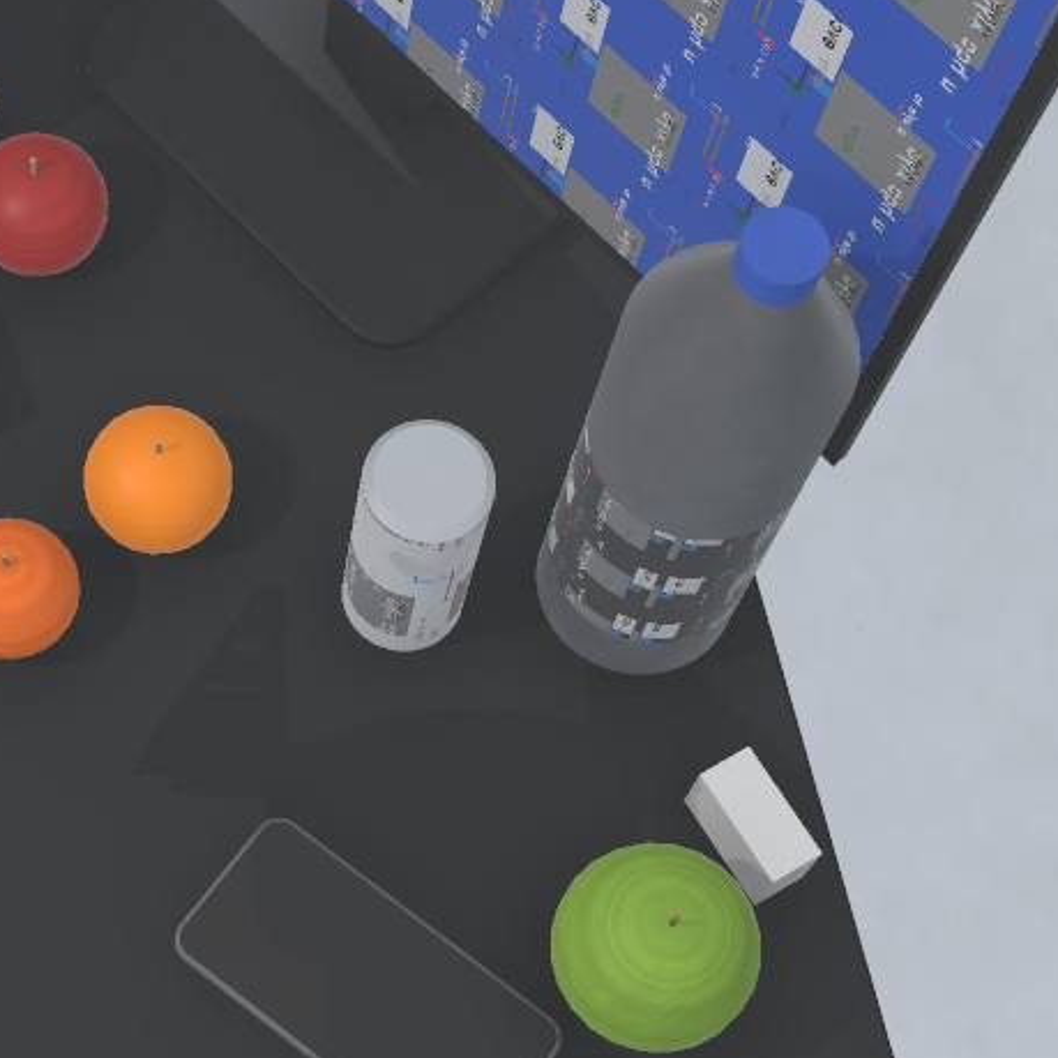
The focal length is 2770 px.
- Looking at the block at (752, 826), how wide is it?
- 3.6 cm.
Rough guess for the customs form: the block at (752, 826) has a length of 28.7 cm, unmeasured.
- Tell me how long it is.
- 5.6 cm.
